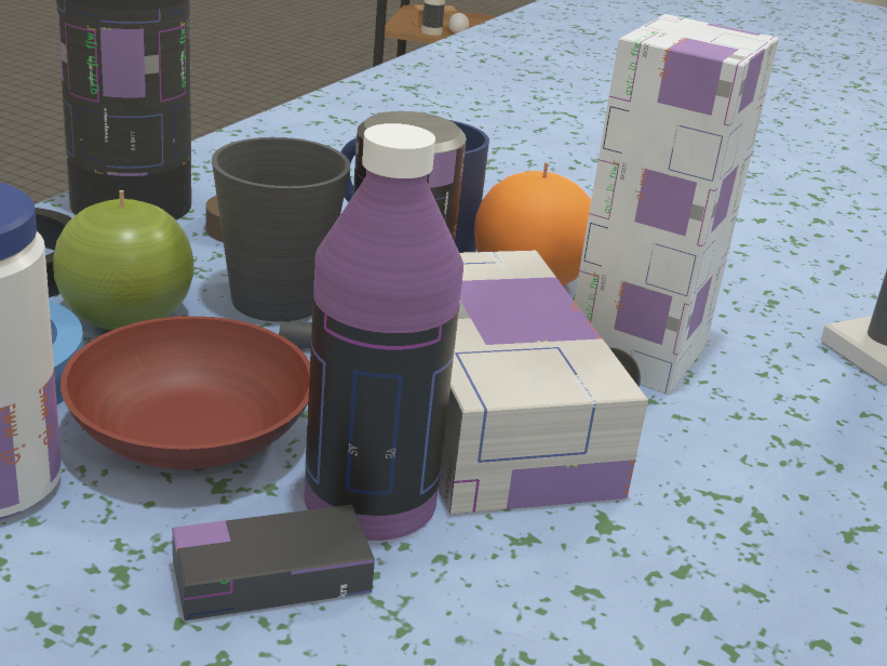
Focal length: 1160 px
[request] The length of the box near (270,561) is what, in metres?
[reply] Roughly 0.085 m.
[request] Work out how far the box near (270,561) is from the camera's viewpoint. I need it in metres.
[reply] Roughly 0.499 m.
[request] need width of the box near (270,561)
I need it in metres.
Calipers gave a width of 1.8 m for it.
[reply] That 1.8 m doesn't fit this picture. I'd estimate 0.041 m.
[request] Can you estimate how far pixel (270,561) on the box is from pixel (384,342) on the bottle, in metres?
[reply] It comes to 0.106 m.
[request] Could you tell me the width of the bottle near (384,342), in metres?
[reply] Around 0.064 m across.
